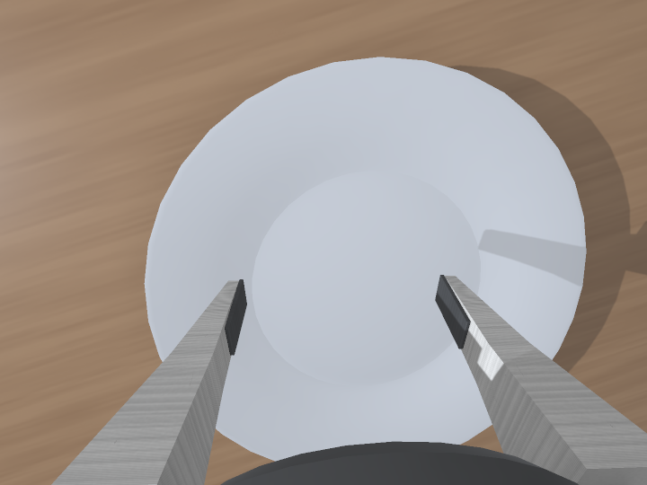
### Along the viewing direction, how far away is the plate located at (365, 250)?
20.4cm

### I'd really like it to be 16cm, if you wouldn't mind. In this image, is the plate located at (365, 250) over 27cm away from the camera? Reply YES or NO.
NO

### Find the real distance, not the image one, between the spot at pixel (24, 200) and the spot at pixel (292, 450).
21.4cm

